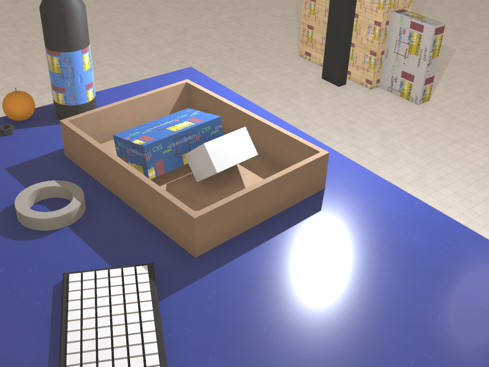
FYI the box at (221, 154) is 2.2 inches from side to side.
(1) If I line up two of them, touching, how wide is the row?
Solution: It works out to 4.4 inches.
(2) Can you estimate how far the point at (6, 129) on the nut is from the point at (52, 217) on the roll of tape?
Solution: 13.7 inches
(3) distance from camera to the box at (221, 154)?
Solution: The camera is 43 inches from the box at (221, 154).
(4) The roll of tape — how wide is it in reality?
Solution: 4.3 inches
